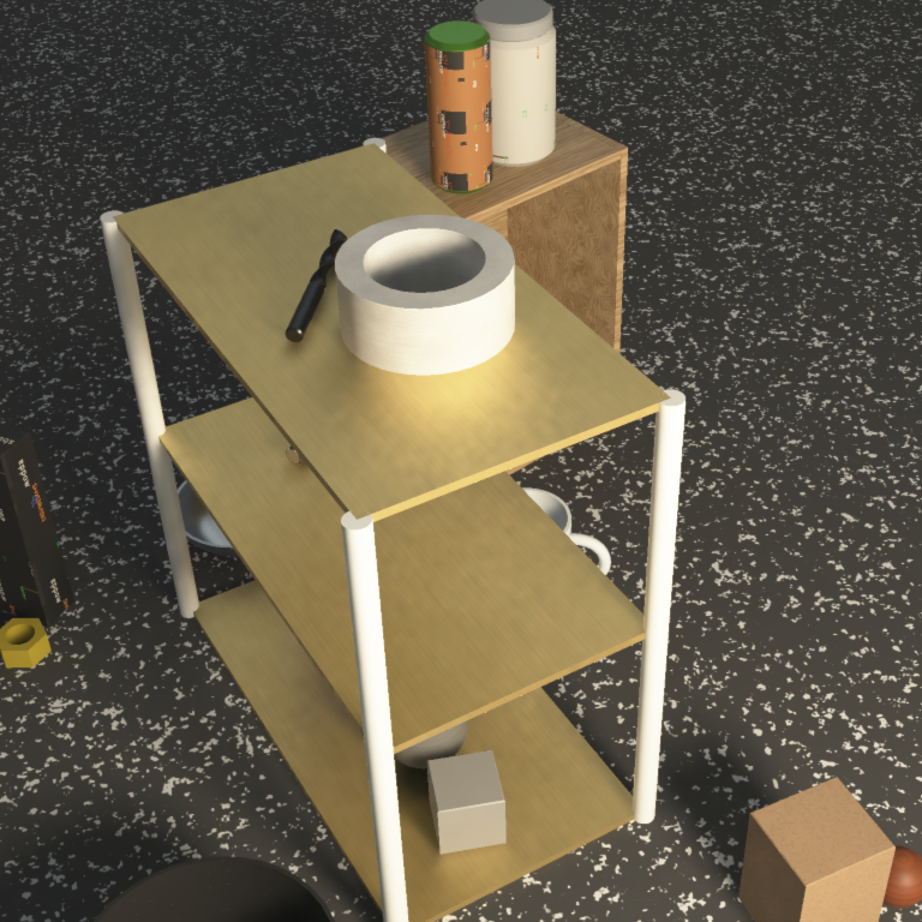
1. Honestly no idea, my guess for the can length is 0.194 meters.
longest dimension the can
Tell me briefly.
Somewhere around 0.139 meters.
